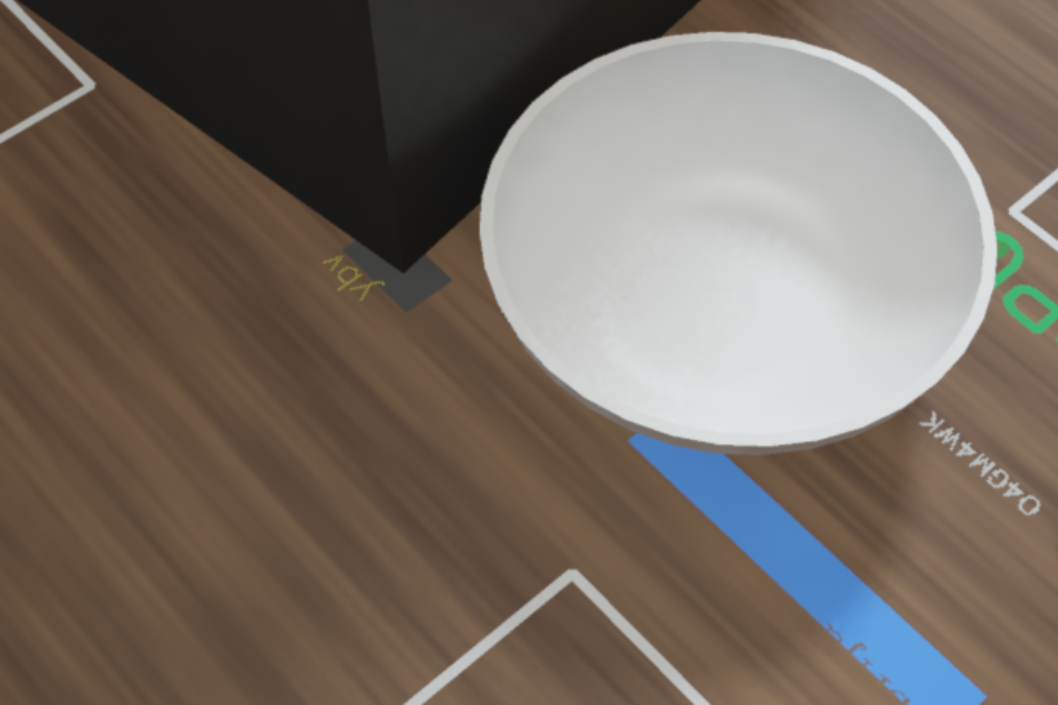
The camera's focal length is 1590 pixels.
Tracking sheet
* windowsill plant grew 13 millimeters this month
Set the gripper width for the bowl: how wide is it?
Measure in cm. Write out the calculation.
Distance from the camera ≈ 37.3 cm
Endpoints: (482, 243), (995, 243)
Size in the image = 995 - 482 = 513 px
Physical size = distance from the camera · size in the image / focal length = 37.3 · 513 / 1590 = 12.0 cm
